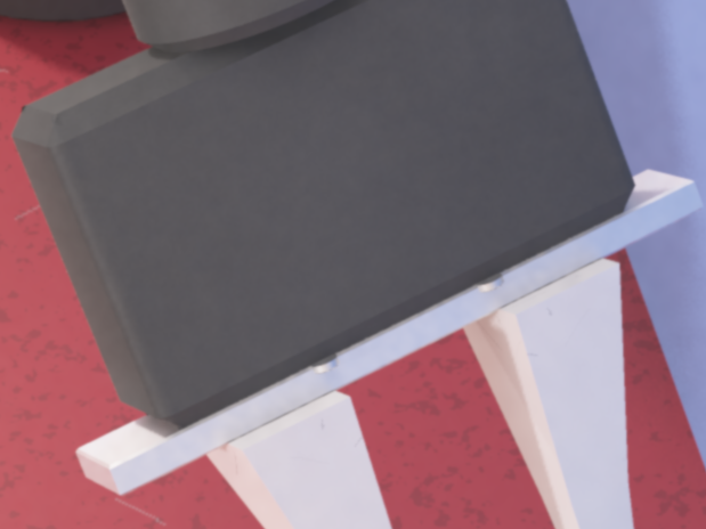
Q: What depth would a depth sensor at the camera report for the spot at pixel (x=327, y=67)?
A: Approximately 829 millimetres.
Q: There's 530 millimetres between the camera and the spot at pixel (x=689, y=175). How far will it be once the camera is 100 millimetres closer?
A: Going by the figure you gave, it's 430 millimetres.
